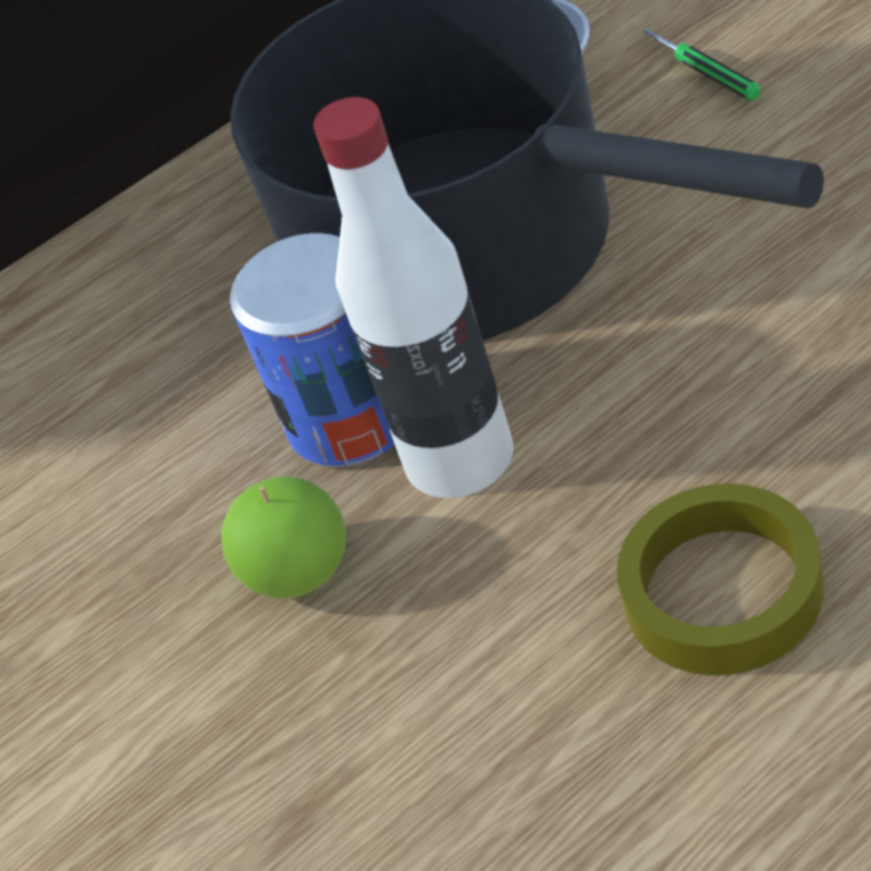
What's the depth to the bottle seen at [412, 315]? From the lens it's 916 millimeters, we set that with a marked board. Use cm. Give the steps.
Depth = 91.6 cm (your figure)
There's nothing to calculate: the depth is 91.6 cm.
